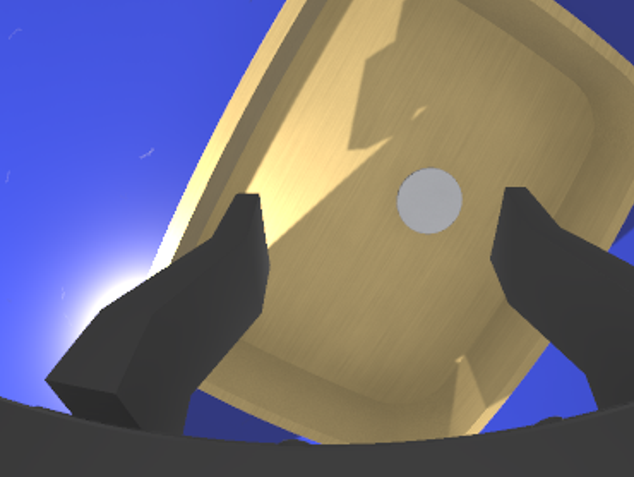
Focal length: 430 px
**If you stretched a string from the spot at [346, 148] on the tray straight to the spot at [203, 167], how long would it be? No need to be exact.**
They're about 5 centimeters apart.

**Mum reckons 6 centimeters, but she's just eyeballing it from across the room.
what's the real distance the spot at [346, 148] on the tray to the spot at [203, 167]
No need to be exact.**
5 centimeters

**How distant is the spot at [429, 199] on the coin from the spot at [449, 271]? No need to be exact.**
Close to 3 centimeters.

